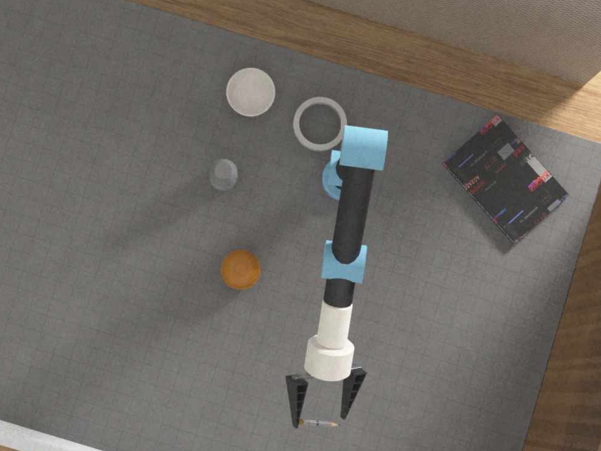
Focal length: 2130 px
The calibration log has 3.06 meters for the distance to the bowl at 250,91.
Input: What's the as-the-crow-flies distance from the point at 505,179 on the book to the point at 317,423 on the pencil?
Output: 0.51 meters
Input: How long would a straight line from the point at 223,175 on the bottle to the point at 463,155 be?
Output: Straight line: 0.35 meters.
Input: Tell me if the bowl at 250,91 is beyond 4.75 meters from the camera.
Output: No.
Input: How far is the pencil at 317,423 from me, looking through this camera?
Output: Depth: 2.76 meters.
